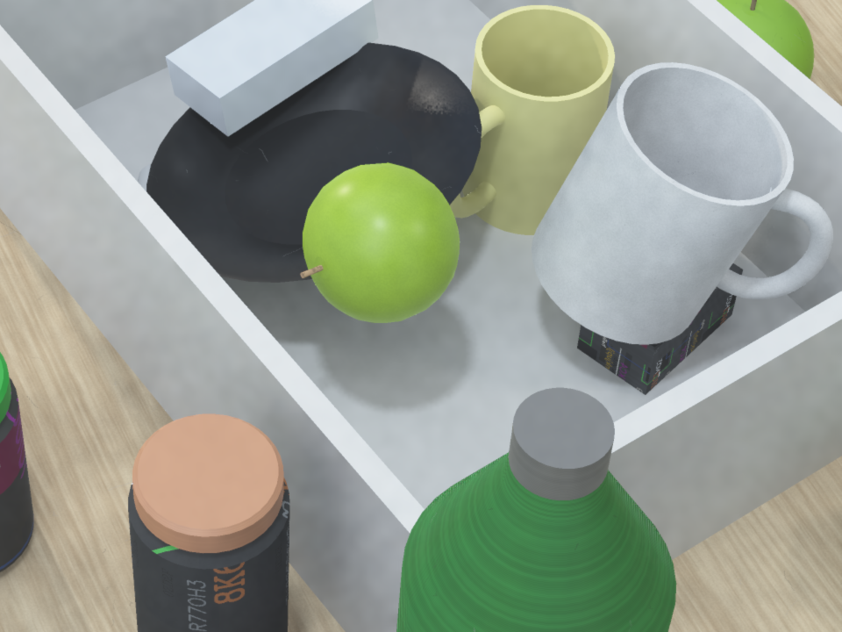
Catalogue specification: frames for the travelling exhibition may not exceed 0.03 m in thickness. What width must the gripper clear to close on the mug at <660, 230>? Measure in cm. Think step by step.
Distance ≈ 101.3 cm
Edges: (579, 156), (800, 287)
Span in pixels = √((800 − 579)² + (287 − 156)²) = 257 px
Focal length ≈ 2270 px
Physical span = distance × span in pixels / focal length = 101.3 × 257 / 2270 = 11.5 cm
